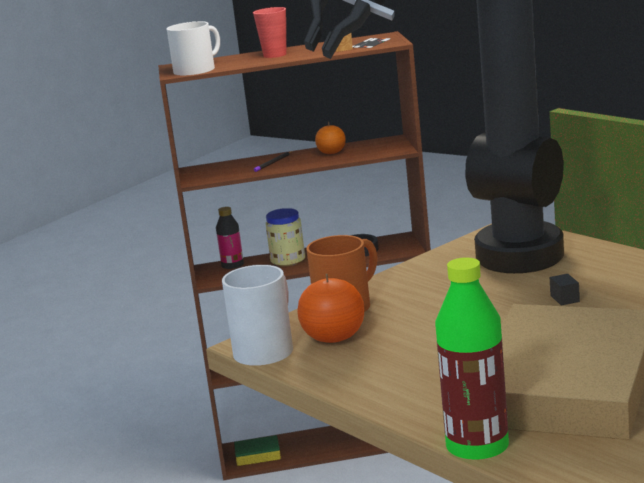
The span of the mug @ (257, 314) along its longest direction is 11.9 cm.
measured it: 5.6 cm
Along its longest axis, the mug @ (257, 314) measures 5.6 cm.
